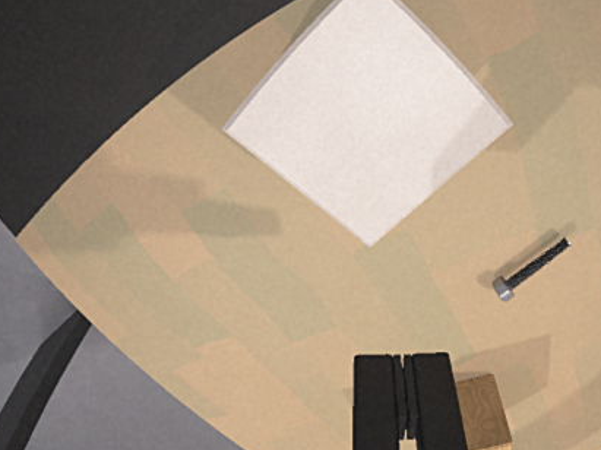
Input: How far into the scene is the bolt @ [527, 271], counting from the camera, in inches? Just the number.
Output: 6.2
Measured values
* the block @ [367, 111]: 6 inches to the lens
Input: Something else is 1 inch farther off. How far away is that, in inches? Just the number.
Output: 7
